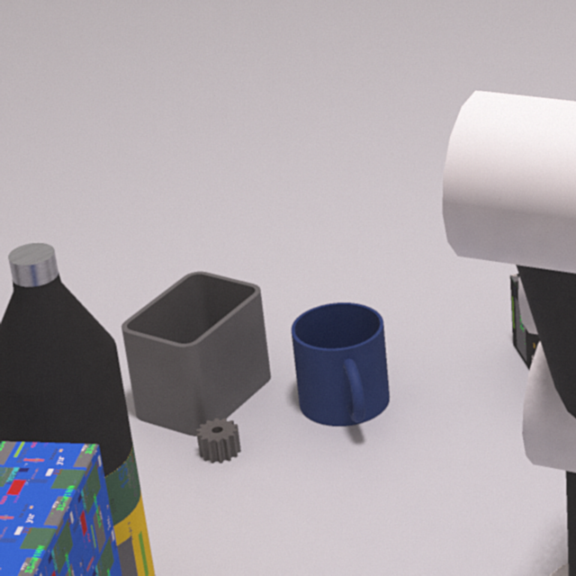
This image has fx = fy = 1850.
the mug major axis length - 0.11m.
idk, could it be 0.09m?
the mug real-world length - 0.11m.
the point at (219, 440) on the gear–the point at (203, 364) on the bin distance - 0.07m.
